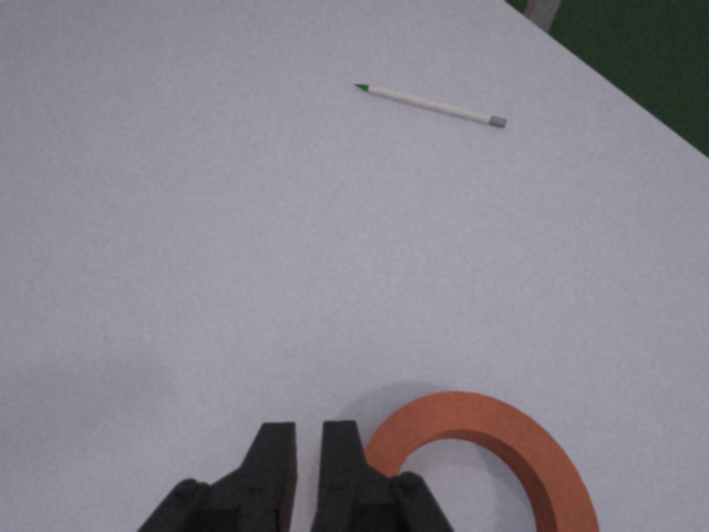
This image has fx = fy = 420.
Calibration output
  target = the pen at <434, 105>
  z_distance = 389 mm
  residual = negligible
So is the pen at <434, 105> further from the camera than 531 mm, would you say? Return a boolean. false
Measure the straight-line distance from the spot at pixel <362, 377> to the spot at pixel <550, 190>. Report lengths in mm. The segment joining the spot at pixel <362, 377> and the spot at pixel <550, 190> has a length of 221 mm.
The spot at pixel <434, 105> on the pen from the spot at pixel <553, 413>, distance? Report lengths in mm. Taking depth into account, the spot at pixel <434, 105> on the pen and the spot at pixel <553, 413> are 278 mm apart.
